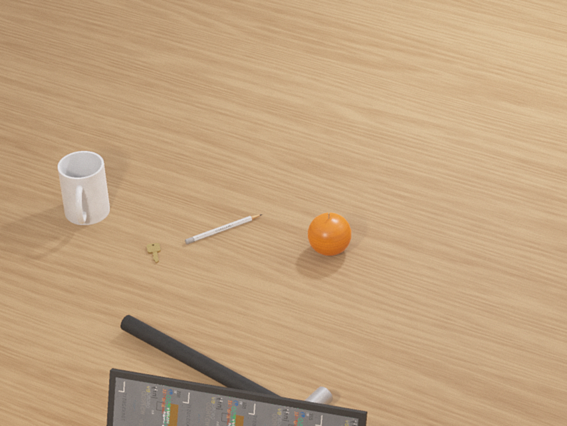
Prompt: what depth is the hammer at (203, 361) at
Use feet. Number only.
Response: 8.3

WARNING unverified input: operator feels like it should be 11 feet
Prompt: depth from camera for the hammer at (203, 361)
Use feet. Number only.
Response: 8.3

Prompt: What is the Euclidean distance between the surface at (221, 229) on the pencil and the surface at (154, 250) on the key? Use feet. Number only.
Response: 0.4

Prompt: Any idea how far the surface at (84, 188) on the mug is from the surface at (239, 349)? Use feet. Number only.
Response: 1.3

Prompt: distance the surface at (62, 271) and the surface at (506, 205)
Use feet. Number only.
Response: 2.3

